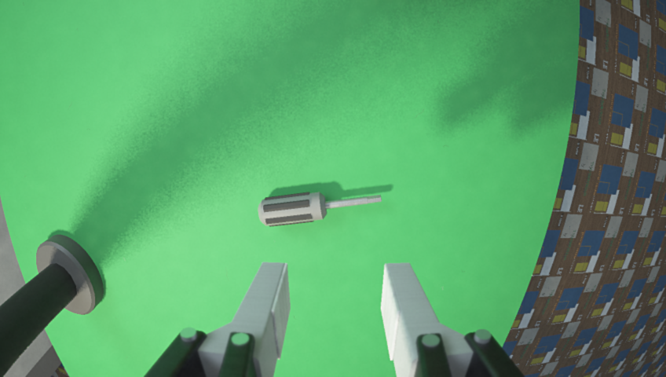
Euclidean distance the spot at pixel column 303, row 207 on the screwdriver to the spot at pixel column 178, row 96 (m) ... 0.123
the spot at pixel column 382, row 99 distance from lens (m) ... 0.218
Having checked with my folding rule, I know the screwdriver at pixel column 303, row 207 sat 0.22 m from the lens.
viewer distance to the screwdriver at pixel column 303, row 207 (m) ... 0.22
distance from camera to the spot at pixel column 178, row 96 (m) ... 0.216
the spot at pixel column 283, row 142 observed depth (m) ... 0.226
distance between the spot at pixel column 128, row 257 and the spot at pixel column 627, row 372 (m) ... 2.59
